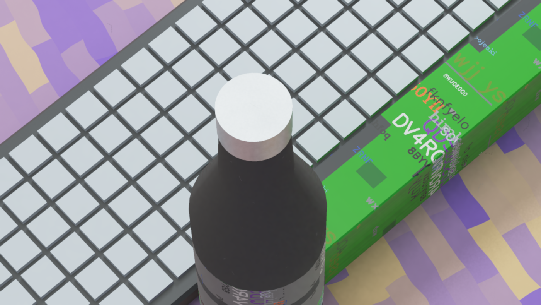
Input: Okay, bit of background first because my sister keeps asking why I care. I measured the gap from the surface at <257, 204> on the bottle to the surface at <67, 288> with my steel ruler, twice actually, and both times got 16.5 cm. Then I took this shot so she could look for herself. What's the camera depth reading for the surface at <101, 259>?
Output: roughly 78.1 cm
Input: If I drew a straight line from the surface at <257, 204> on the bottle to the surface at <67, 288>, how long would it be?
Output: 16.5 cm
